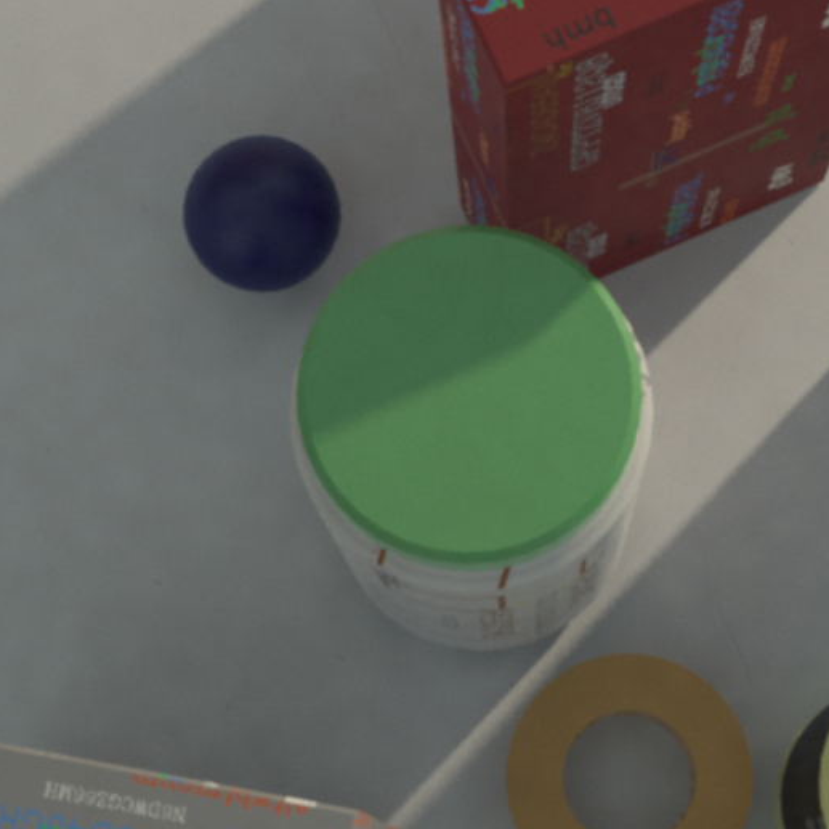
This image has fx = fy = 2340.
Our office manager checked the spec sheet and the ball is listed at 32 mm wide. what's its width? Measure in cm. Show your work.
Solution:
True size = 3.2 cm (as stated)
There's nothing to calculate: the width is 3.2 cm.
